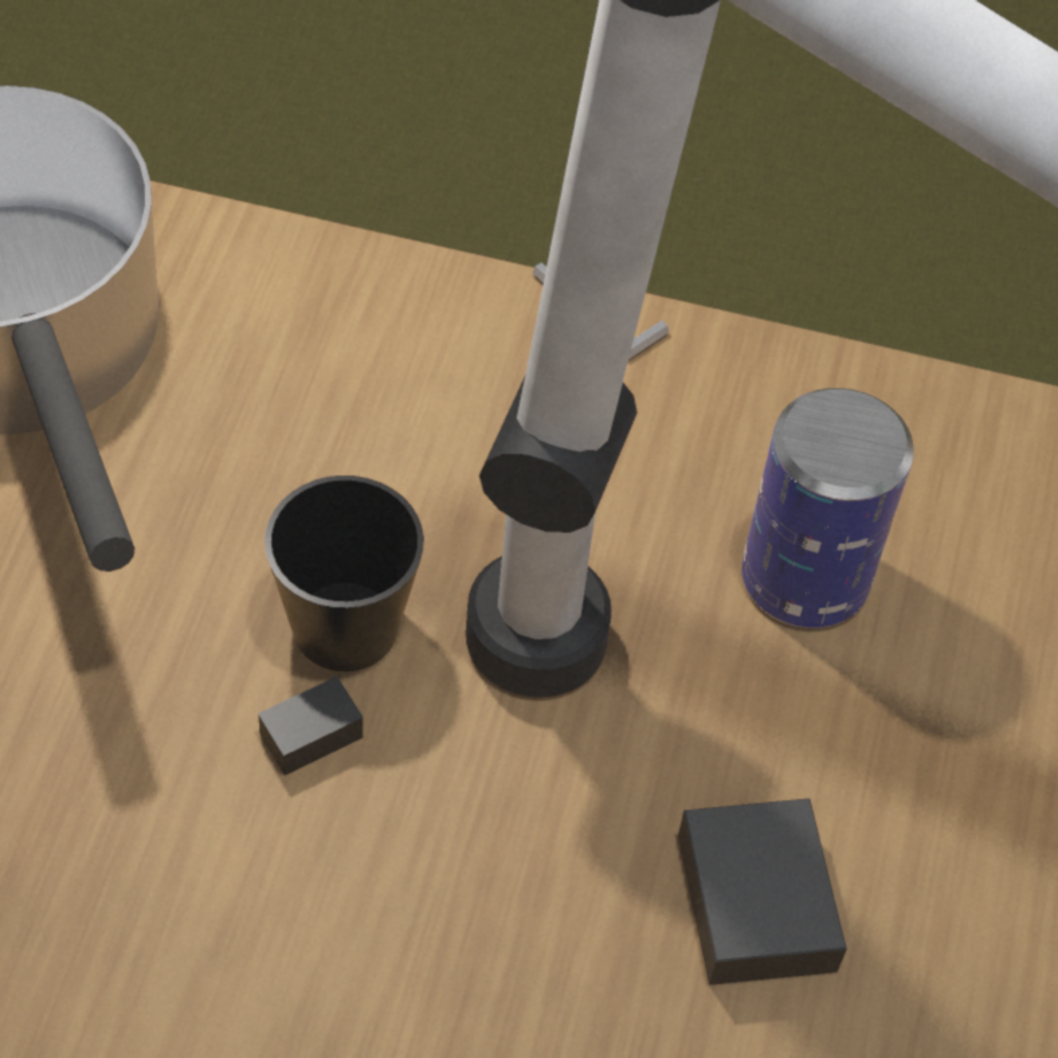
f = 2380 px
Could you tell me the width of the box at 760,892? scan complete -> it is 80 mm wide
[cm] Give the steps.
Physical size = 8.0 cm (your figure)
There's nothing to calculate: the width is 8.0 cm.
